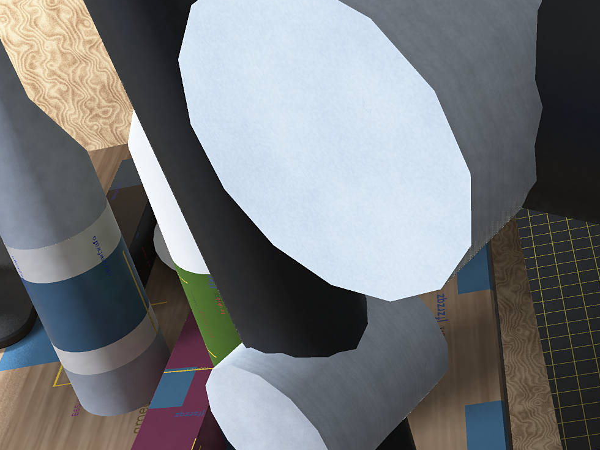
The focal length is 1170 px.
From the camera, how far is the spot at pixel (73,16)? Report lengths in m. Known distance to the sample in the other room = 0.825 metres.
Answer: 1.34
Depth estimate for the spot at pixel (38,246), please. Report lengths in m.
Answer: 0.777
